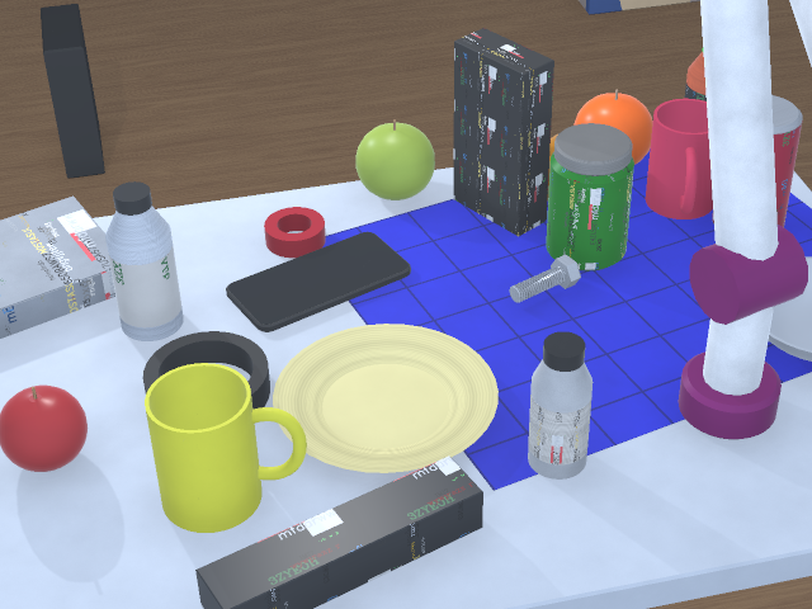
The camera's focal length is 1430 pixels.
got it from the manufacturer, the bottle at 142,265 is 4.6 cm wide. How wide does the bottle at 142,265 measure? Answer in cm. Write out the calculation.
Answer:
True size ≈ 4.6 cm (given)
There's nothing to calculate: the width is 4.6 cm.
